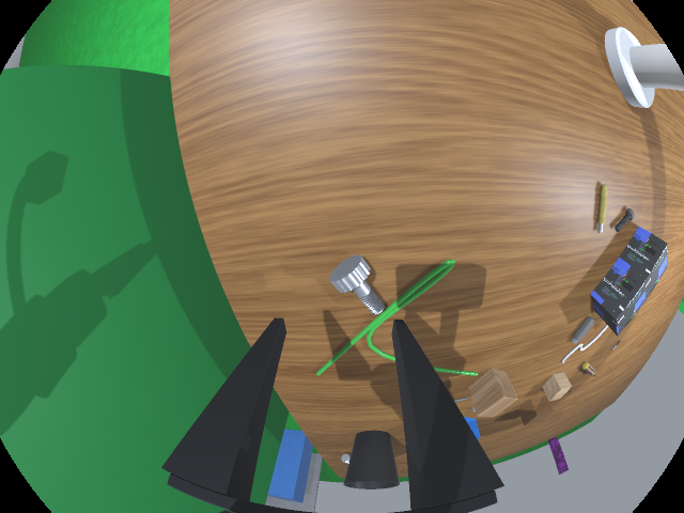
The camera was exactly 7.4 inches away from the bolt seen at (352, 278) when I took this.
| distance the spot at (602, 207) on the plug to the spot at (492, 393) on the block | 10.8 inches |
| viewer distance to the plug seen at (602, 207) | 6 inches |
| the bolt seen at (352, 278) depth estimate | 7.4 inches |
